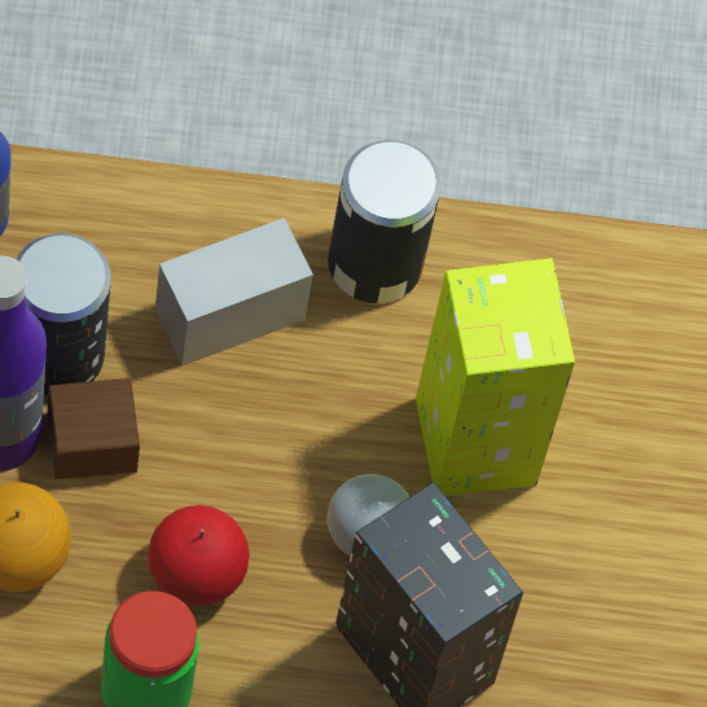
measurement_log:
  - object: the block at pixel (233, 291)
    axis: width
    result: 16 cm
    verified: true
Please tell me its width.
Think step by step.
Actual span = 16.0 cm (from the question)
No estimate is needed, so the answer is 16.0 cm.
